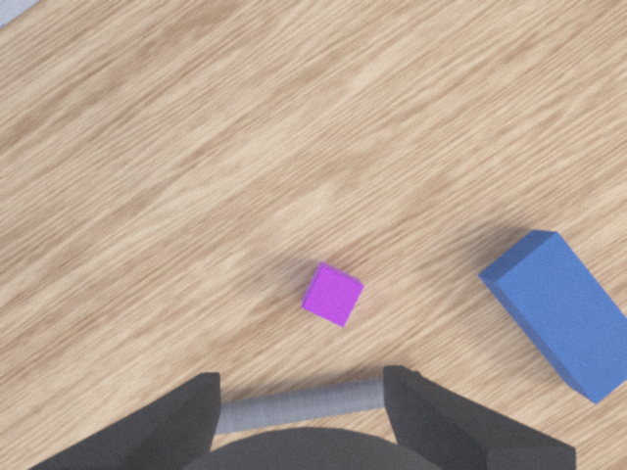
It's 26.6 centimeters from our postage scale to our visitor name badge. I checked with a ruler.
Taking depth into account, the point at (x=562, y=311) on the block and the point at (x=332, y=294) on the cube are 12 centimeters apart.
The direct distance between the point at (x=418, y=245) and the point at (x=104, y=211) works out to 17.7 centimeters.
